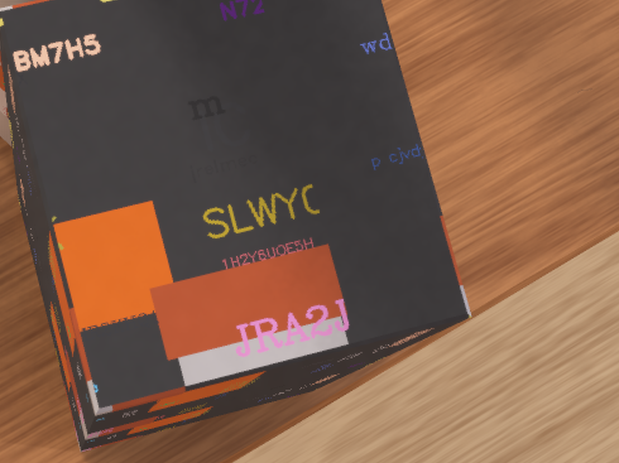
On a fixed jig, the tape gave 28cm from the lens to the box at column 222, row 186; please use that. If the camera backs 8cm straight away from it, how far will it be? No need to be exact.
36cm.
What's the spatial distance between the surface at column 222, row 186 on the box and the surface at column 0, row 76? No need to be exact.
Roughly 12cm.
